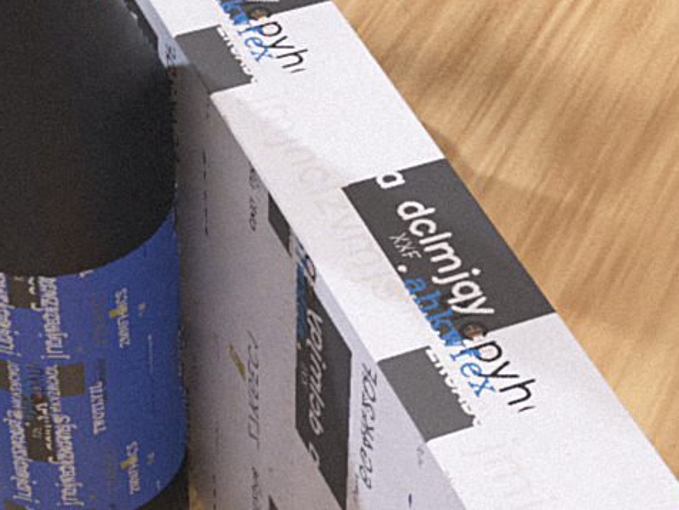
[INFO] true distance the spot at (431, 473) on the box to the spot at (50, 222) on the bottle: 14.9 centimetres
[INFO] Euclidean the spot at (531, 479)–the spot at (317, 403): 9.9 centimetres
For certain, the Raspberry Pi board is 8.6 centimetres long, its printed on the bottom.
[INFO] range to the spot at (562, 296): 83.5 centimetres
